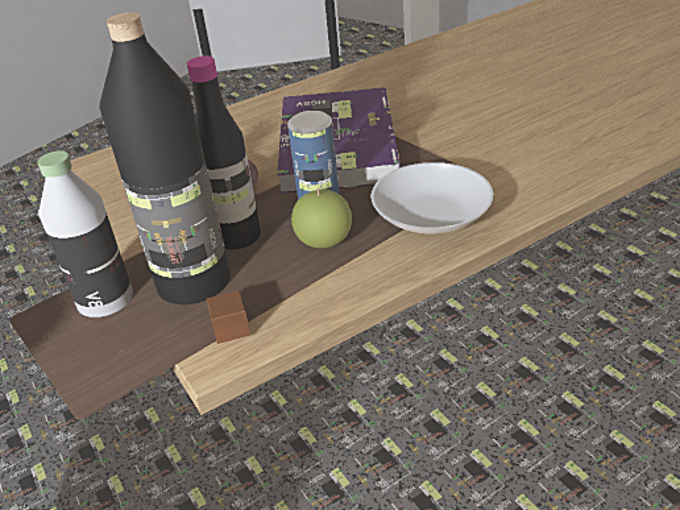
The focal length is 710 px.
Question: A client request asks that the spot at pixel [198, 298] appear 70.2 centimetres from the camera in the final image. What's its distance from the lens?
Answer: 79.3 centimetres

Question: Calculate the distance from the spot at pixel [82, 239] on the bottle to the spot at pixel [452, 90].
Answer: 68.5 centimetres

